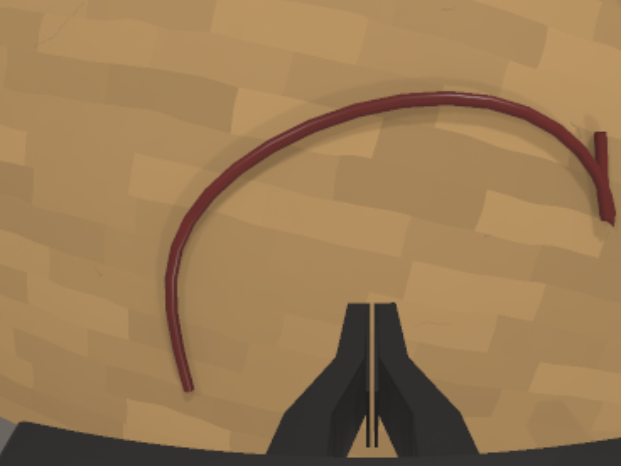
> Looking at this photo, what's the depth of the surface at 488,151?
229 millimeters
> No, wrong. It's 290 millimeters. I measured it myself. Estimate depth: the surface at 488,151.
290 millimeters
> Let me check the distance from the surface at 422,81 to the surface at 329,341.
180 millimeters
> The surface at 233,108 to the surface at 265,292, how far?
120 millimeters
